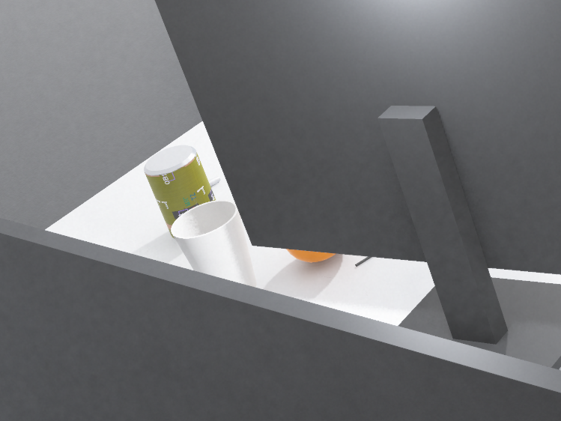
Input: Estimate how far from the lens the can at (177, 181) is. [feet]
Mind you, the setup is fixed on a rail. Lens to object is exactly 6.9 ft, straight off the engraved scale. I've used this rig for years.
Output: 6.9 ft
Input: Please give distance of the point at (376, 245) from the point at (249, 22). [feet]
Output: 0.9 ft
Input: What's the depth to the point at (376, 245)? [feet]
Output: 5.7 ft
